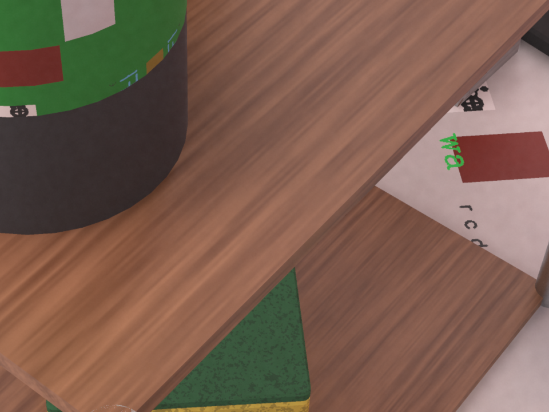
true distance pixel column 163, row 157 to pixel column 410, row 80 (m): 0.076
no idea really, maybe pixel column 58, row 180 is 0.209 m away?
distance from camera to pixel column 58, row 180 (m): 0.297
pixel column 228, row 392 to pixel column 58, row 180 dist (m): 0.253
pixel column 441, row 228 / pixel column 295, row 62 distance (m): 0.295
